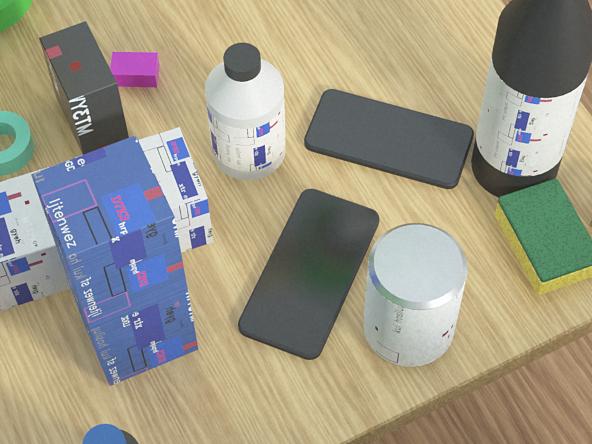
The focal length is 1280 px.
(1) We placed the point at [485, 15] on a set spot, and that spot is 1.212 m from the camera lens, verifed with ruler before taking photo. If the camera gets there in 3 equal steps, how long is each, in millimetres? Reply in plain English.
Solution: That comes to 404 mm.
